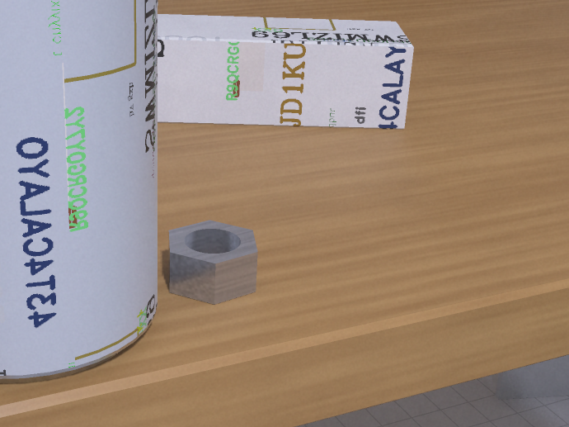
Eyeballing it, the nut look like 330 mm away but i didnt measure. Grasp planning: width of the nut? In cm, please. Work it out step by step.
Distance ≈ 28.8 cm
Endpoints: (168, 260), (256, 263)
Size in the image = √((256 − 168)² + (263 − 260)²) = 88 px
Focal length ≈ 990 px
True size = distance × size in the image / focal length = 28.8 × 88 / 990 = 2.6 cm
